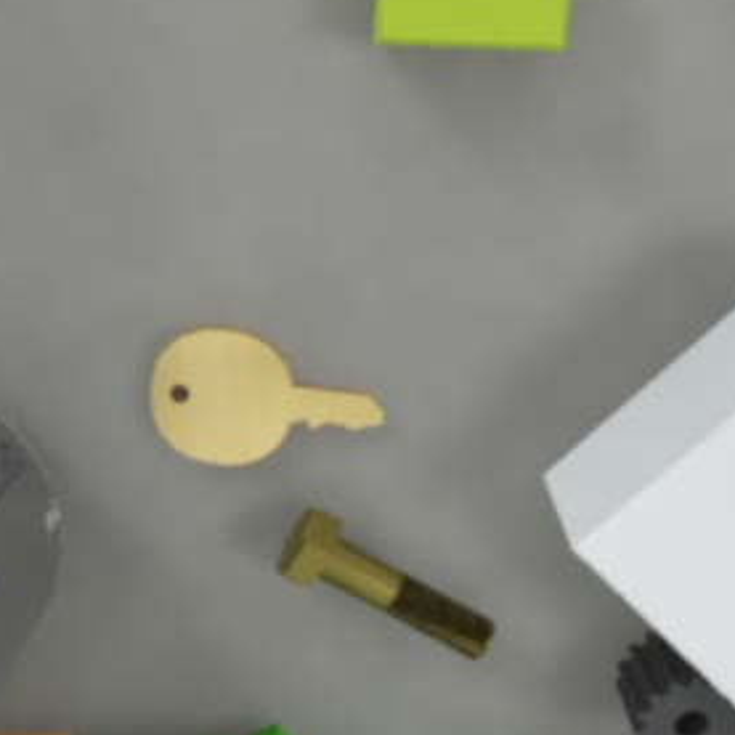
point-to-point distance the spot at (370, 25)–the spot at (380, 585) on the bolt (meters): 0.107
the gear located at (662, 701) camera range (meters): 0.214
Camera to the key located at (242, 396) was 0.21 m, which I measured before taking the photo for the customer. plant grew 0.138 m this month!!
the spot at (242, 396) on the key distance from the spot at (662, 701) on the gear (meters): 0.108
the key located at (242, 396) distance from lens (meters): 0.21
